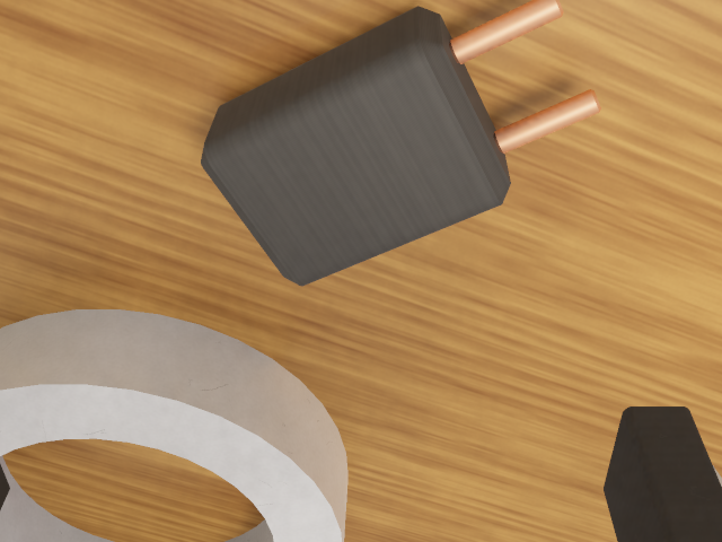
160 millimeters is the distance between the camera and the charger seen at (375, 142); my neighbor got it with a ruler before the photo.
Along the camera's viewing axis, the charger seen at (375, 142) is 160 millimeters out.
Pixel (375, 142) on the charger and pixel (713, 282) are 103 millimeters apart.
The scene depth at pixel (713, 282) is 207 millimeters.
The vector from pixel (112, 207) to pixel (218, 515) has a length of 122 millimeters.
